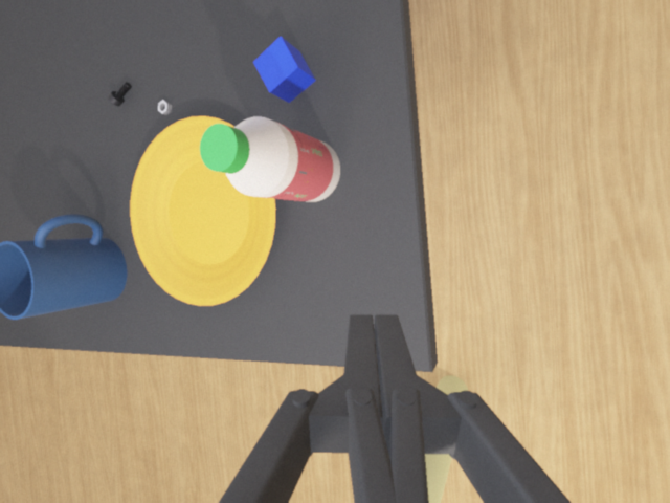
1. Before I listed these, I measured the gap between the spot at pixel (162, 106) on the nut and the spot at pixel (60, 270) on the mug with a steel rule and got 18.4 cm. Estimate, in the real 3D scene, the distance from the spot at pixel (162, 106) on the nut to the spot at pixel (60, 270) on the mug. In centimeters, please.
18.4
